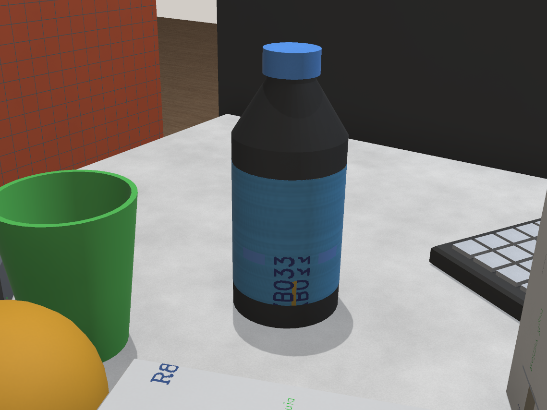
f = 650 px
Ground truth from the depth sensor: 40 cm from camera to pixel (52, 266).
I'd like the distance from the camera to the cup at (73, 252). 40 cm
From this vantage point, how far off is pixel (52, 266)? 40 cm
